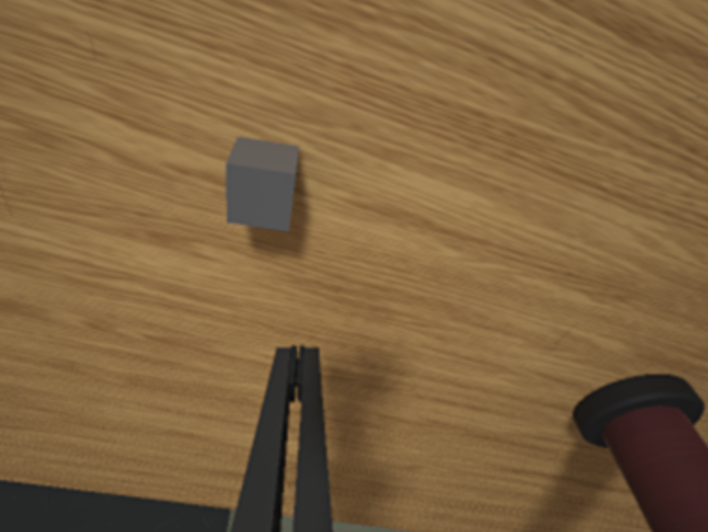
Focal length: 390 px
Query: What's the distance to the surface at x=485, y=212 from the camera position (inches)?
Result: 8.8 inches
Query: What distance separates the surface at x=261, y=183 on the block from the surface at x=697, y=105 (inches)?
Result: 7.8 inches
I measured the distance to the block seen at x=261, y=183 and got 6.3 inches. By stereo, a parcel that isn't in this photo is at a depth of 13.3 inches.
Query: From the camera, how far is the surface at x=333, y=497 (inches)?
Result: 17.3 inches
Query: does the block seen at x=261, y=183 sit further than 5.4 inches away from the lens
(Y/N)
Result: Y
